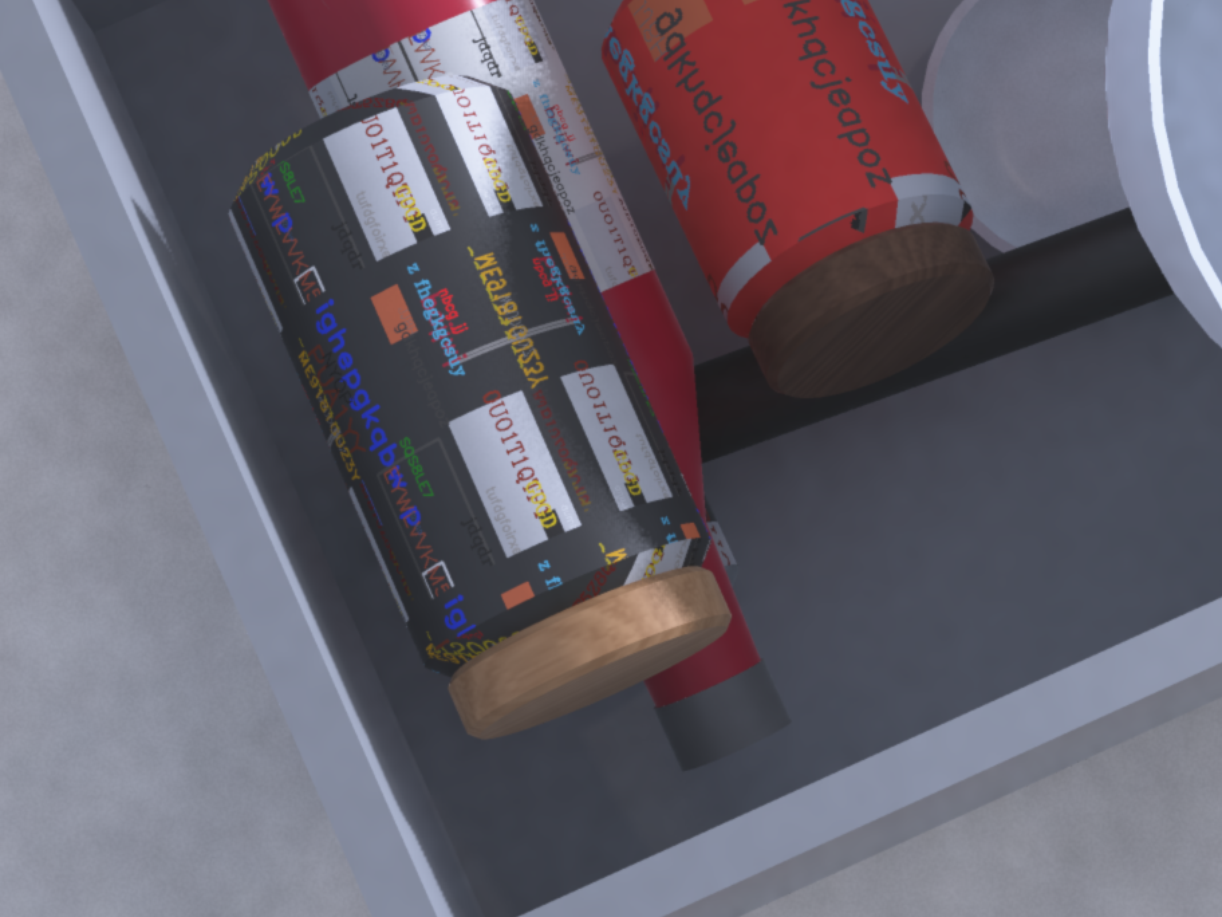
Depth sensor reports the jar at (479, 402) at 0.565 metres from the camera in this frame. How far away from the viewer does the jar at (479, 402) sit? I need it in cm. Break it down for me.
Depth: about 56.5 cm (given)
Answer: 56.5 cm
